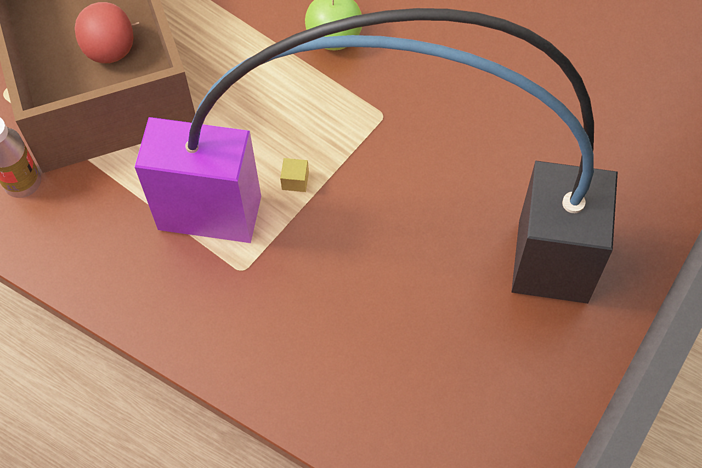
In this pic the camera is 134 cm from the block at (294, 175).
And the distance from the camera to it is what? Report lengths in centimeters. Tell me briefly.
From what you told me, 134 cm.

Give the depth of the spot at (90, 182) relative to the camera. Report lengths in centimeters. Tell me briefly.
137 cm.

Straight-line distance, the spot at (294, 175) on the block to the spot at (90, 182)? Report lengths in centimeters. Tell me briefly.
26 cm

